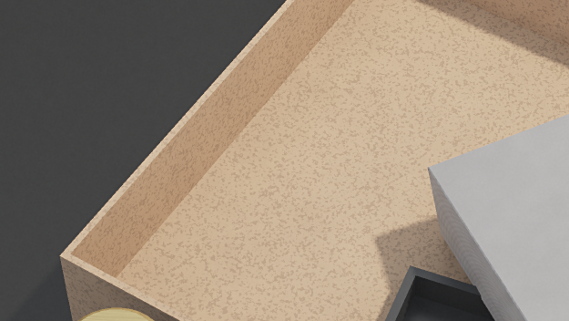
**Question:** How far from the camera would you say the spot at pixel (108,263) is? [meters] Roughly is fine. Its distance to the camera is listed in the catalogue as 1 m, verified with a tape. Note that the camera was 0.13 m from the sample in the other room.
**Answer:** 1 m.

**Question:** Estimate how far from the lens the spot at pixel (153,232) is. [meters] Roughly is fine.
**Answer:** ~1 m.

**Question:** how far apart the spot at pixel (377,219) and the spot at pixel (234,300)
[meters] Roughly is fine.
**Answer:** ~0.1 m.

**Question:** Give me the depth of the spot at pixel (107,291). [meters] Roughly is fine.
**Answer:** ~1 m.

